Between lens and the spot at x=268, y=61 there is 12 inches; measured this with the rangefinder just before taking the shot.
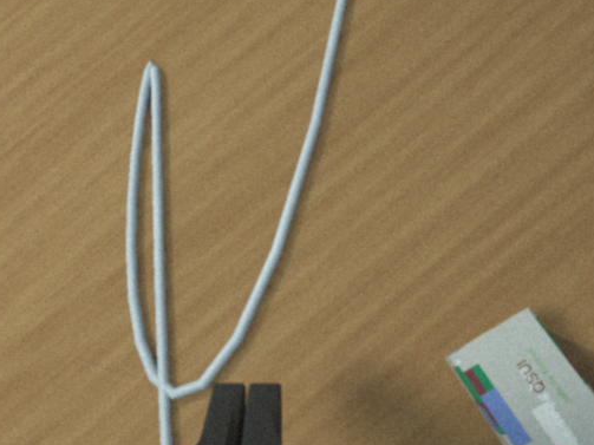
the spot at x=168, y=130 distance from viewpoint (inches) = 12
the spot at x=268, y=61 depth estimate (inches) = 12
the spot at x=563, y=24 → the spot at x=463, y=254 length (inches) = 5
